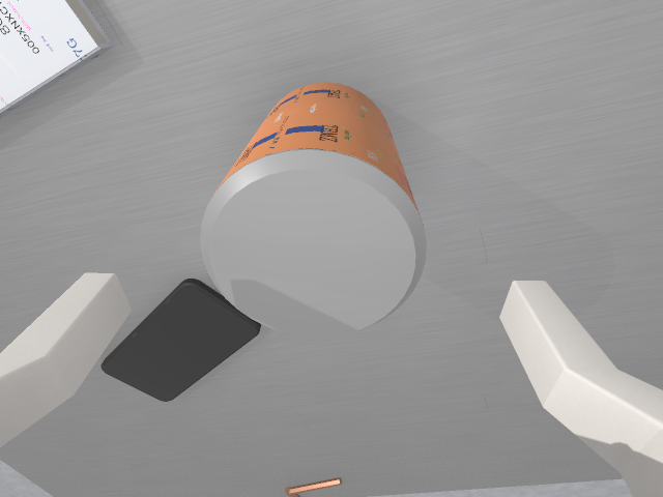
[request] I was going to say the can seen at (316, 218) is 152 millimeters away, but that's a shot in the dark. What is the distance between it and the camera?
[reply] 107 millimeters
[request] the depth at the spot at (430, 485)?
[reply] 430 millimeters
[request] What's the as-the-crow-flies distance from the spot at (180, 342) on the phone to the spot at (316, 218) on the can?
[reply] 233 millimeters
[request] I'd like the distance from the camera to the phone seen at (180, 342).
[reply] 291 millimeters
